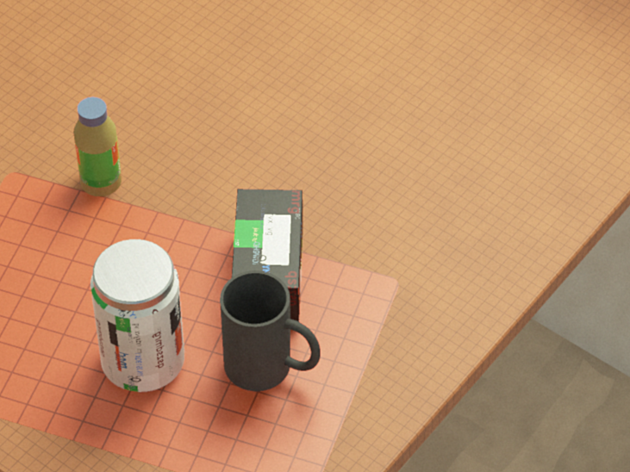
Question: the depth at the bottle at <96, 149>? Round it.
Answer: Approximately 217 centimetres.

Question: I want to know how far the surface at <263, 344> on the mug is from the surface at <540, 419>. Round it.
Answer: Just about 107 centimetres.

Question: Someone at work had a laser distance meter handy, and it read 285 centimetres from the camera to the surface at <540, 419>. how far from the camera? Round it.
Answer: It's 285 centimetres, as stated.

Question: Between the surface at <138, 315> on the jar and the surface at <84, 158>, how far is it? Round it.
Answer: Straight line: 26 centimetres.

